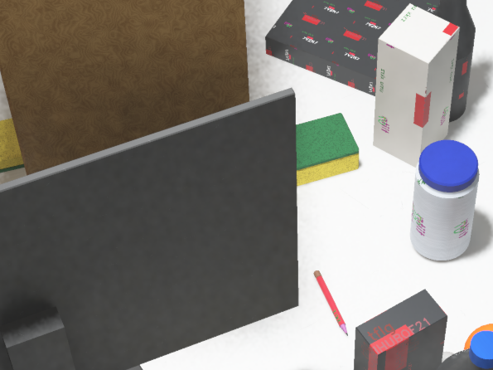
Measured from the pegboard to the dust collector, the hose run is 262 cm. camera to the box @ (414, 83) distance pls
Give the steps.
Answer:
Physical span ≈ 9.3 cm
Endpoints: (376, 81), (451, 90)
Span in the image = √((451 − 376)² + (90 − 81)²) = 76 px
Focal length ≈ 1470 px
Depth = focal length × physical span ÷ span in the image = 1470 × 9.3 ÷ 76 = 179.9 cm
